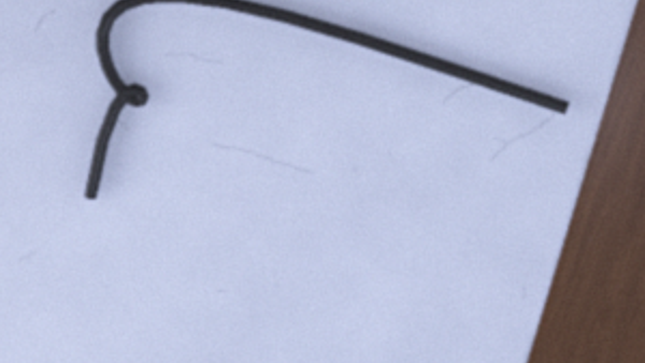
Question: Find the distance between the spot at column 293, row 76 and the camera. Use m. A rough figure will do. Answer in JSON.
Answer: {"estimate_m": 0.32}

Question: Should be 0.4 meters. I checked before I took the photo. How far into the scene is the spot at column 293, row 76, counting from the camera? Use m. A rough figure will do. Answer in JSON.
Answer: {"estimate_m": 0.4}

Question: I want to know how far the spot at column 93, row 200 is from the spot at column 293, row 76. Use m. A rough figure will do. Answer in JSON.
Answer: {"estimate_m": 0.11}

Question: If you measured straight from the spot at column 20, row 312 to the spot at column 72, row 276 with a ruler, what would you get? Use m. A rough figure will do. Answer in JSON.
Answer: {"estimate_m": 0.03}

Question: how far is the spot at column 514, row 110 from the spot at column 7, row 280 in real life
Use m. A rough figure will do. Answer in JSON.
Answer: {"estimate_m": 0.25}

